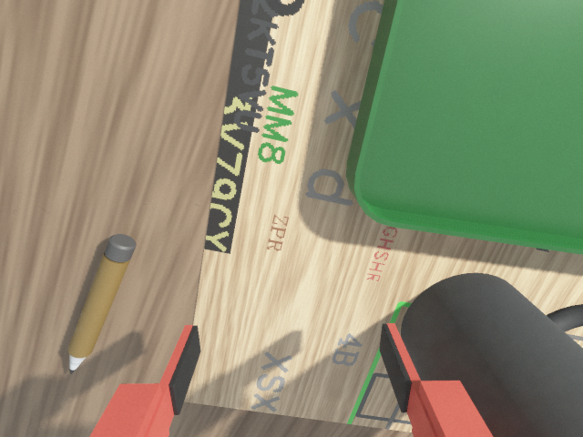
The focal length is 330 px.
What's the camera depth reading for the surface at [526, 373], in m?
The camera is 0.12 meters from the surface at [526, 373].

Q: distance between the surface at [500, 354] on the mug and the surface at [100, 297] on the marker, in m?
It's about 0.18 meters.

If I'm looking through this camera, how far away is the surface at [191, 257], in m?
Around 0.17 meters.

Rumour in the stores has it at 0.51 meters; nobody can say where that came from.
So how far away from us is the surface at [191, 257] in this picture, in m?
Estimated at 0.17 meters.

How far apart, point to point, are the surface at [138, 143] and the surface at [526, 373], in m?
Close to 0.18 meters.

